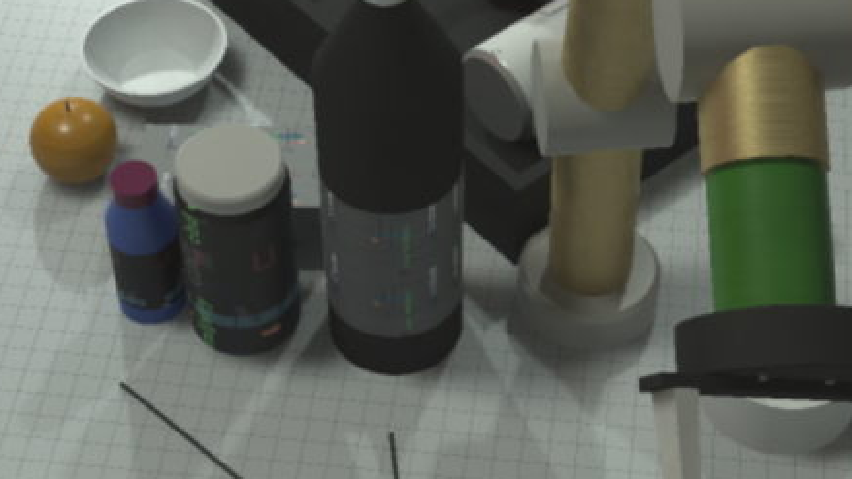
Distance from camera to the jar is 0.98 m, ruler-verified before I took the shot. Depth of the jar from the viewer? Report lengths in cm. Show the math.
Distance ≈ 98.0 cm (from the question)
There's nothing to calculate: the depth is 98.0 cm.
